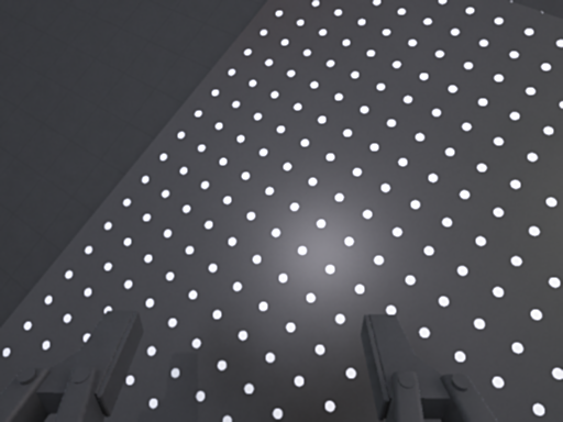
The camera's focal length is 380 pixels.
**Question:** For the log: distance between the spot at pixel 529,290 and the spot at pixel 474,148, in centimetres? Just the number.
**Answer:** 6.9

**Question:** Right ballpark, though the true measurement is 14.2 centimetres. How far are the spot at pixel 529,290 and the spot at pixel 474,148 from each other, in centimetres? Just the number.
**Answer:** 14.2

